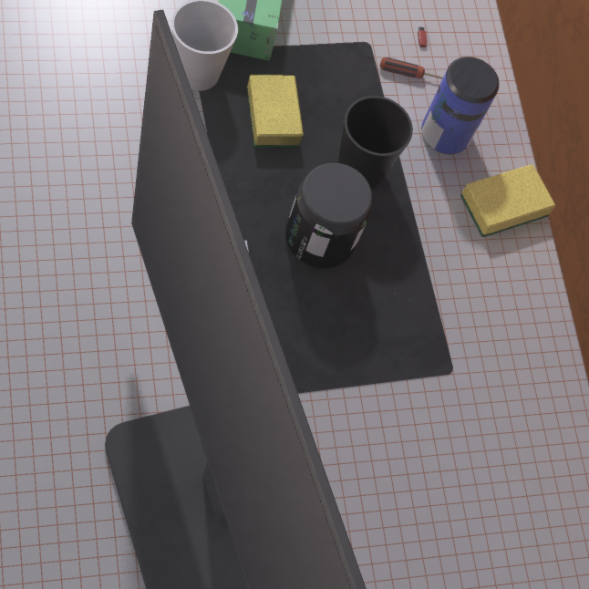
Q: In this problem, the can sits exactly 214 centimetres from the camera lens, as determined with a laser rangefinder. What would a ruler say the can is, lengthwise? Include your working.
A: Depth = 214.0 cm (as stated)
Opposite edges: (437, 150), (482, 60)
Span in the image = √((482 − 437)² + (150 − 60)²) = 101 px
Focal length ≈ 1260 px
True span = depth × span in the image / focal length = 214.0 × 101 / 1260 = 17.2 cm
